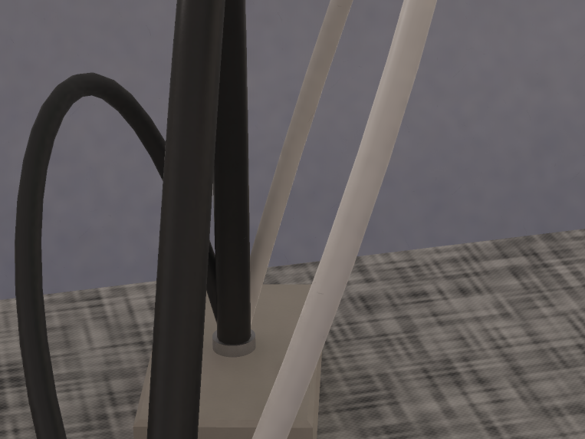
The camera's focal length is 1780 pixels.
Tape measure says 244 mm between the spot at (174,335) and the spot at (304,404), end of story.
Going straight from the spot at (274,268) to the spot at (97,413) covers 168 mm.
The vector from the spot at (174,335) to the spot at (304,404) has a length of 244 mm.
